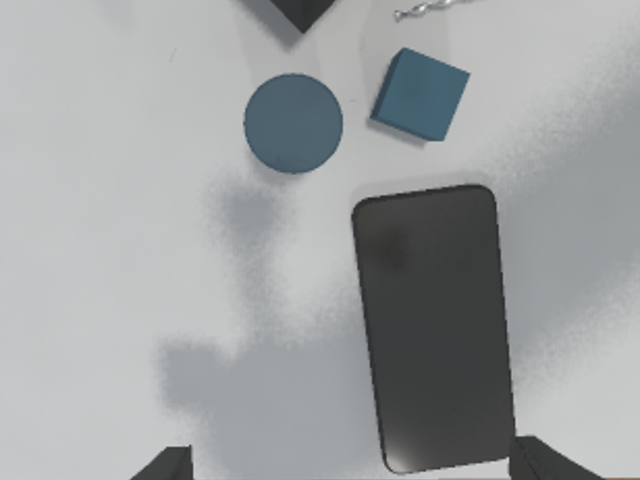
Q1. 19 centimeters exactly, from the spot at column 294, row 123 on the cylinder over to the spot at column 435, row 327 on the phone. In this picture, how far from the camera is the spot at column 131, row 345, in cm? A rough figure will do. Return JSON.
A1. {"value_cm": 36}

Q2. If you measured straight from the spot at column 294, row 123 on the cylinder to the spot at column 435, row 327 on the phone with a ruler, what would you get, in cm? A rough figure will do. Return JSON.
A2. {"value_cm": 19}

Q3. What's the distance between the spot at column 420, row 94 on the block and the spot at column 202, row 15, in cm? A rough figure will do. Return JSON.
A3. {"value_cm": 14}

